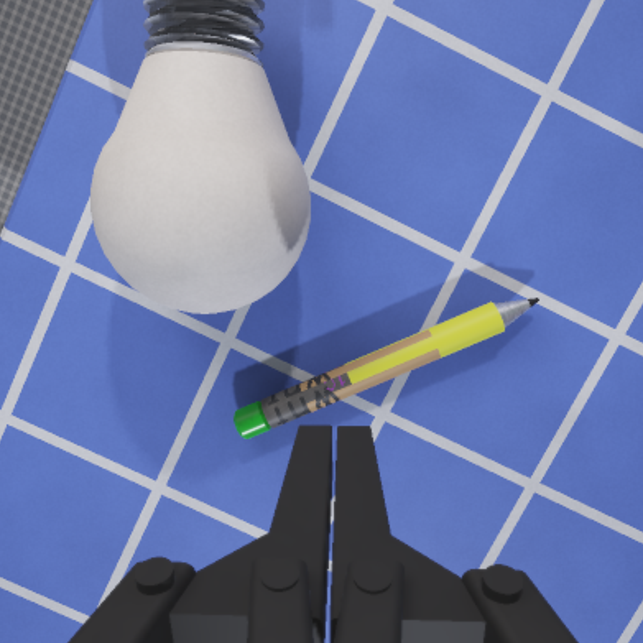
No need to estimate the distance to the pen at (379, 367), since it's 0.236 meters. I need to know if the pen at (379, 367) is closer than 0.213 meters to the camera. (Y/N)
N
